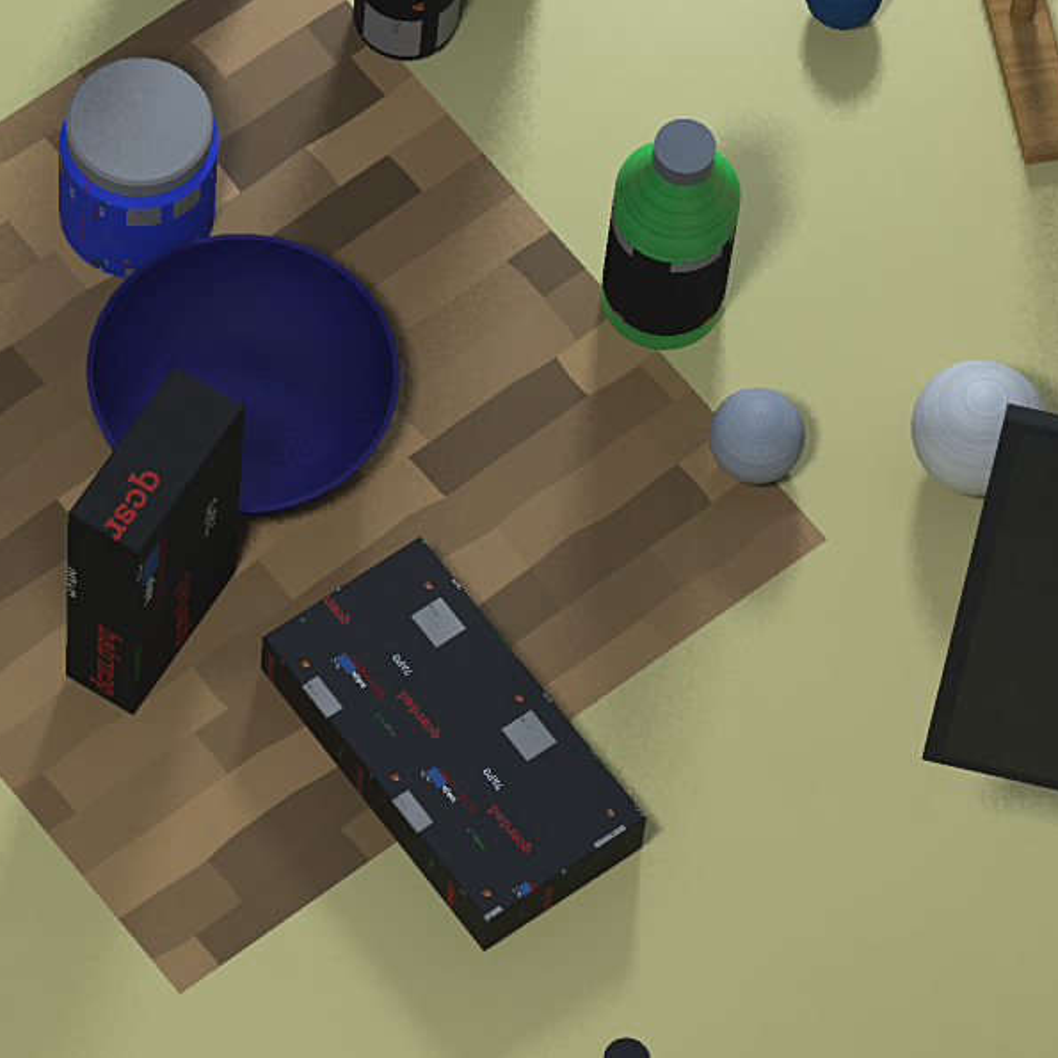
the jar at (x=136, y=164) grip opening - 0.08 m
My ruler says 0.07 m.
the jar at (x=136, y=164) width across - 0.07 m
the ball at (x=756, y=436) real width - 0.04 m
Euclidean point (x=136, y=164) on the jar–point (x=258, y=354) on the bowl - 0.11 m
